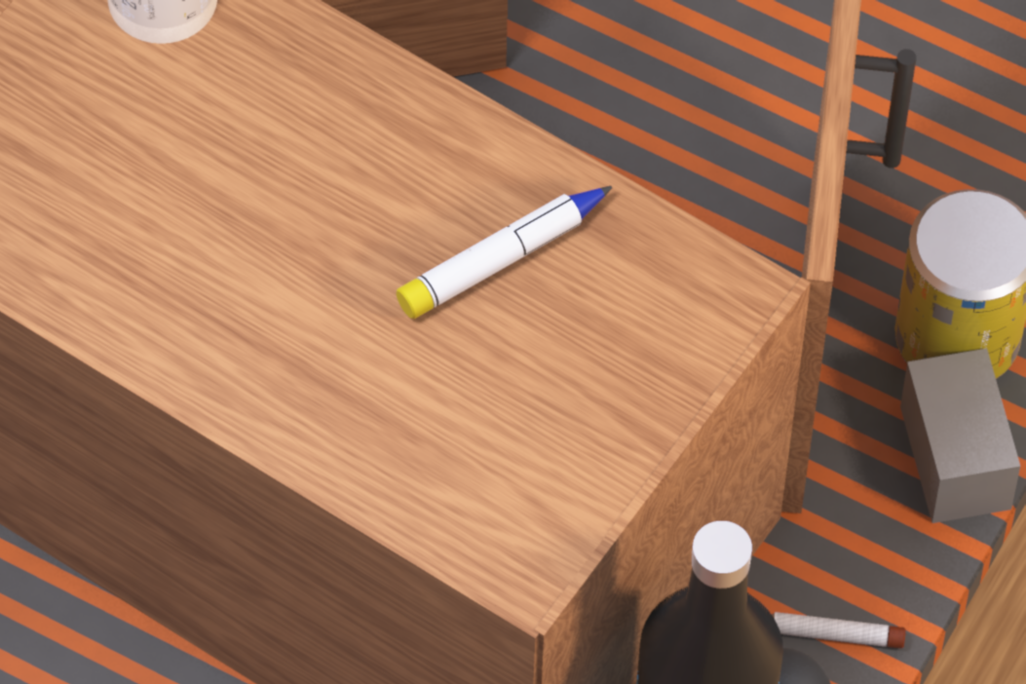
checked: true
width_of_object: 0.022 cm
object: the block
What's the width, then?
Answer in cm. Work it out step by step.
0.022 cm can't be right, so I'll go by the picture.
Depth ≈ 299.4 cm
Edge pixels: (912, 448), (1007, 422)
Size in the image = √((1007 - 912)² + (448 - 422)²) = 98 px
Focal length ≈ 5220 px
Physical size = depth · size in the image / focal length = 299.4 · 98 / 5220 = 5.6 cm
